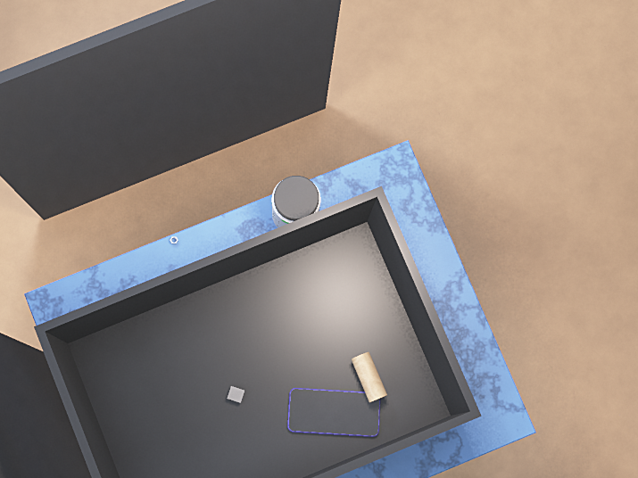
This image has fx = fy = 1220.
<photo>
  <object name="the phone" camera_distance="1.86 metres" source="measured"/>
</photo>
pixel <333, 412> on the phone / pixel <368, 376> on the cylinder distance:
0.08 metres.
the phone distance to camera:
1.86 metres.
